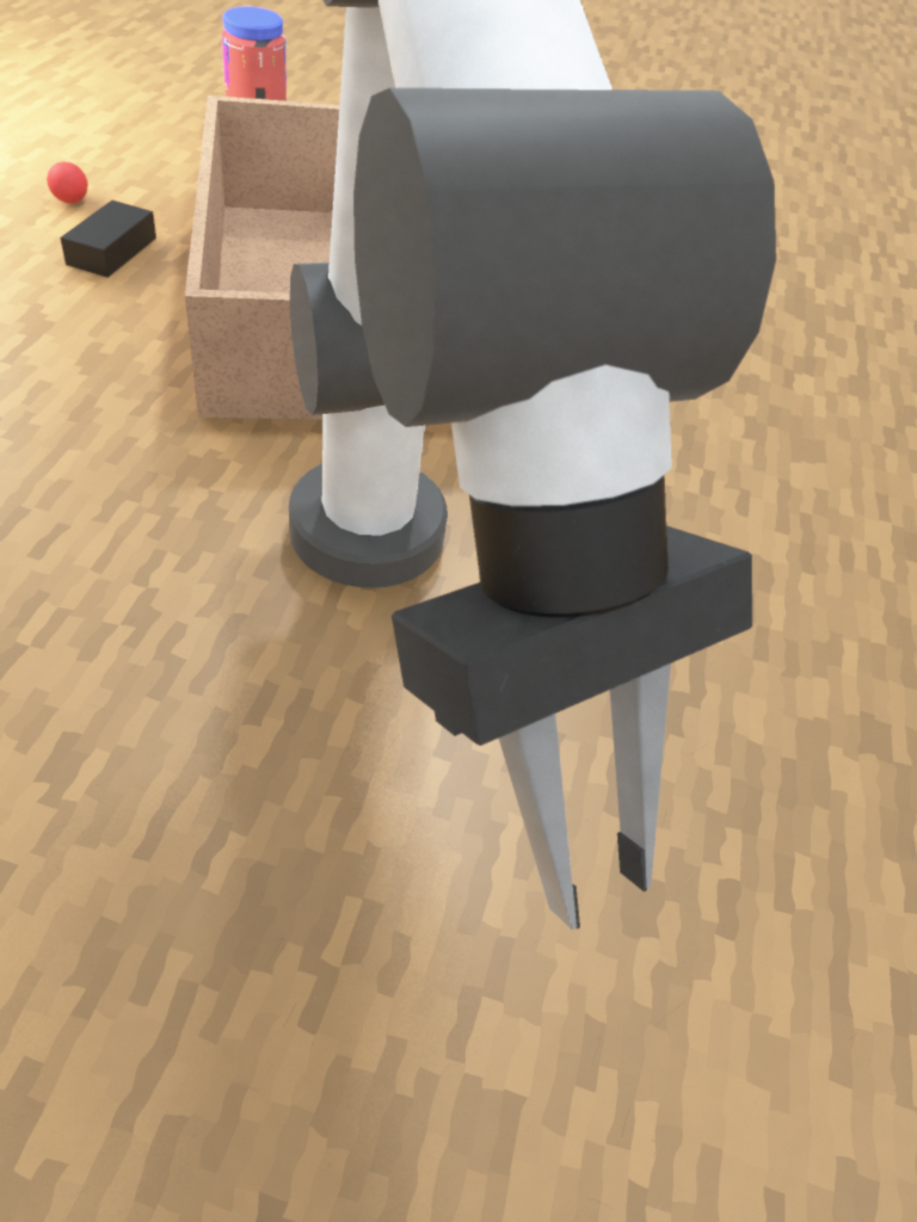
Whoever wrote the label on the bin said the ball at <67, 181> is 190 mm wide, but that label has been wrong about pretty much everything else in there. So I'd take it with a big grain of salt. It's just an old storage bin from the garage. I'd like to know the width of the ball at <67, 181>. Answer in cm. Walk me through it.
Distance ~ 103.4 cm
Endpoints: (50, 190), (84, 173)
Size in pixels = sqrt((84 - 50)**2 + (190 - 173)**2) = 38 px
Focal length ~ 940 px
Real size = distance * size in pixels / focal length = 103.4 * 38 / 940 = 4.2 cm
